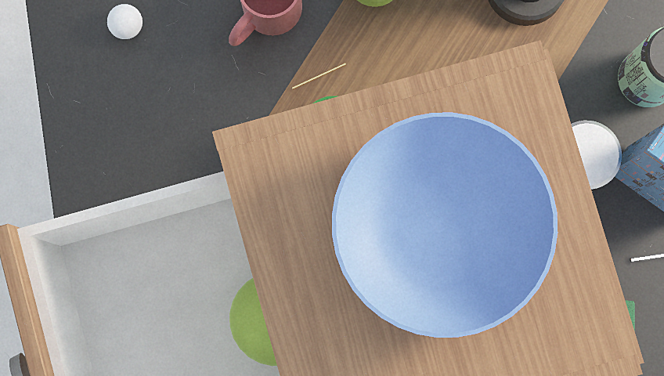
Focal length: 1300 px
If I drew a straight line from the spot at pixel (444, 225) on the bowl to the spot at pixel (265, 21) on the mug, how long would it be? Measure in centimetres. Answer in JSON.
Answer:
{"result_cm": 54}
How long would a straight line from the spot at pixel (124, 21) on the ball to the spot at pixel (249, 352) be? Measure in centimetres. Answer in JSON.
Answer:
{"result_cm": 54}
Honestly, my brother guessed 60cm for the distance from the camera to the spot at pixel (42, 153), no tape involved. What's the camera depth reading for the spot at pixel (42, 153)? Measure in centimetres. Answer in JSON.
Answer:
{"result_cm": 235}
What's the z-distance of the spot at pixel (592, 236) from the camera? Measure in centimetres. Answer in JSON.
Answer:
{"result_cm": 97}
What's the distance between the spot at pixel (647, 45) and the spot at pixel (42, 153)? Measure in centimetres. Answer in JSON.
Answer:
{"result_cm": 130}
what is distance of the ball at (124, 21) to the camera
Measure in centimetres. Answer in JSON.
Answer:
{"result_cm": 147}
